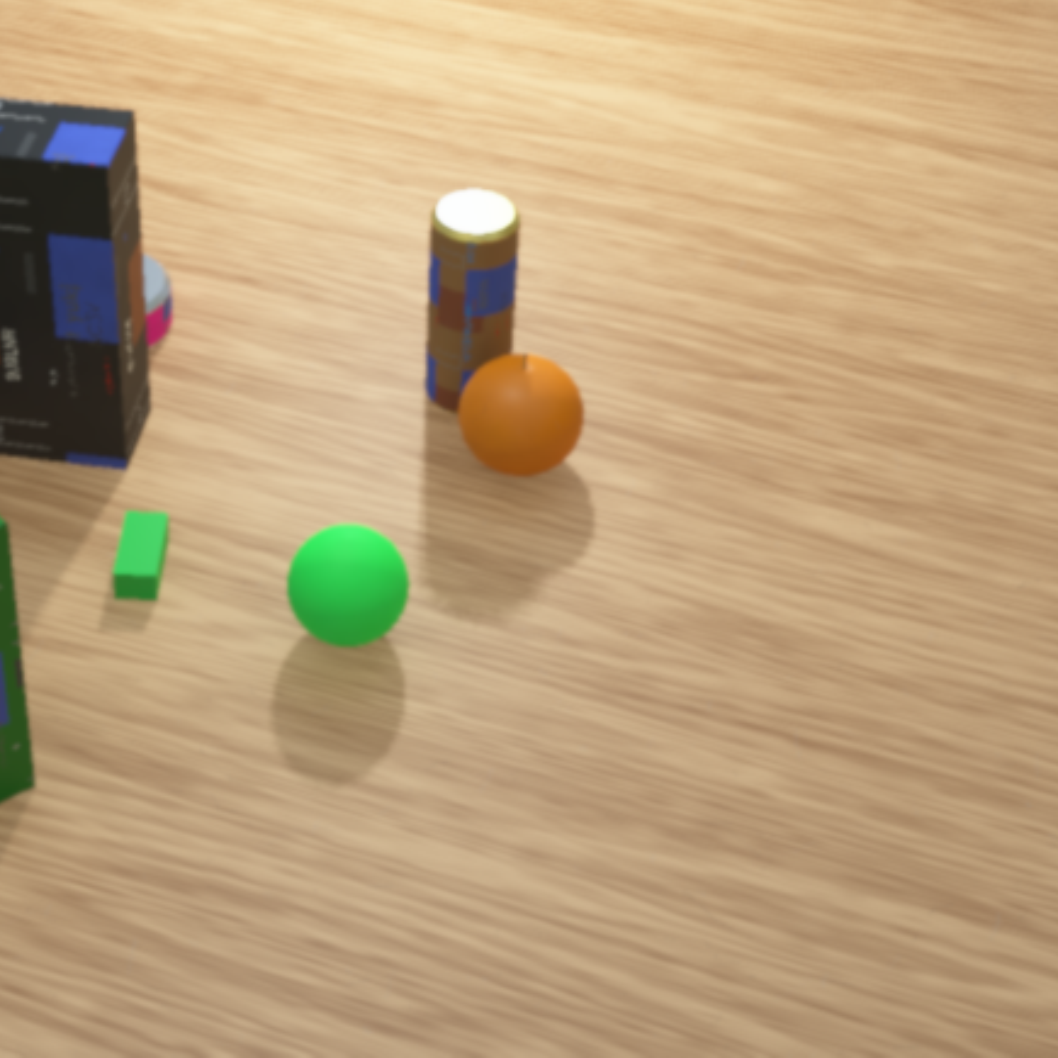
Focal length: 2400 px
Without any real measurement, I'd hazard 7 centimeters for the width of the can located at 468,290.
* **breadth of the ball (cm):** 6
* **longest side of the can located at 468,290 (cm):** 12
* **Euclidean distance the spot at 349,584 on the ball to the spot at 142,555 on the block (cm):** 14
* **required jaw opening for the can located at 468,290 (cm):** 5
